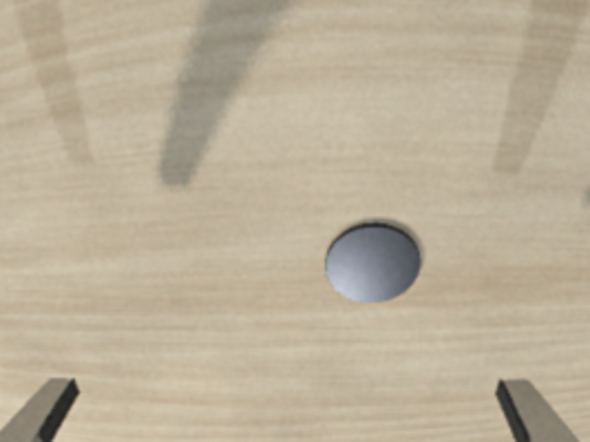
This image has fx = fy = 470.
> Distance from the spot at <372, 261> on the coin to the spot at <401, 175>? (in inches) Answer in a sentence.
Measured point to point, the spot at <372, 261> on the coin and the spot at <401, 175> are 0.9in apart.
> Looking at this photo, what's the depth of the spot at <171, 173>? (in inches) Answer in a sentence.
The z-distance from the camera to the spot at <171, 173> is 4.3in.
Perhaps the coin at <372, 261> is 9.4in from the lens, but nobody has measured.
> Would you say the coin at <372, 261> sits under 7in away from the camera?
Yes
